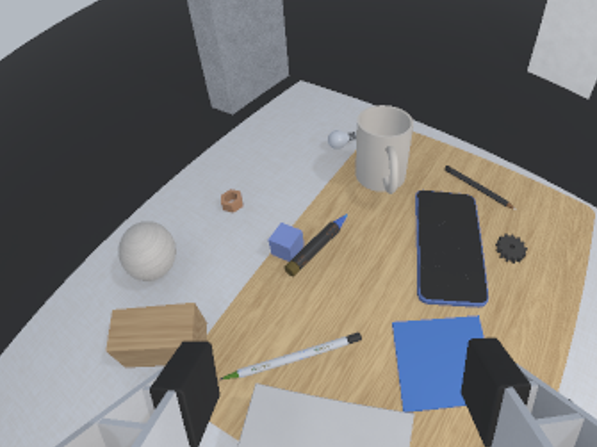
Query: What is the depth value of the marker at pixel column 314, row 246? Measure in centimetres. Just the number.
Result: 44.6
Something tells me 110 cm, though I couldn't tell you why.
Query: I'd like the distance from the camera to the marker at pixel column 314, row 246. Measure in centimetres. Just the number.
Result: 44.6
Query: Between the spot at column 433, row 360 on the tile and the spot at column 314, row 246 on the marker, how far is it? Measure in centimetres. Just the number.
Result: 17.5
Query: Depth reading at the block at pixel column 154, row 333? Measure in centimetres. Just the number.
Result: 36.2
